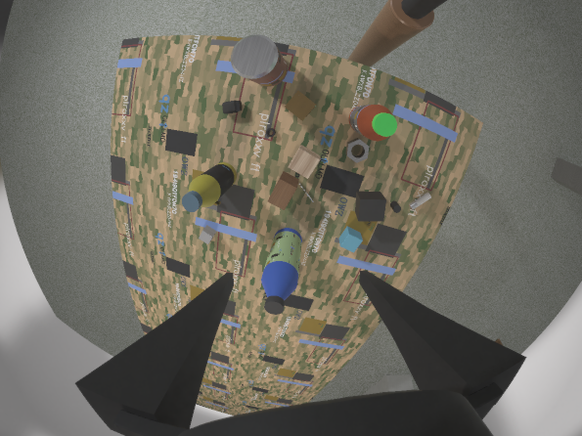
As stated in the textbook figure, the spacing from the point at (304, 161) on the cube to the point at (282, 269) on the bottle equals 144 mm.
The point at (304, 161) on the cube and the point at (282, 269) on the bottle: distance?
144 mm
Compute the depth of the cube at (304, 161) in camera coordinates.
309 mm
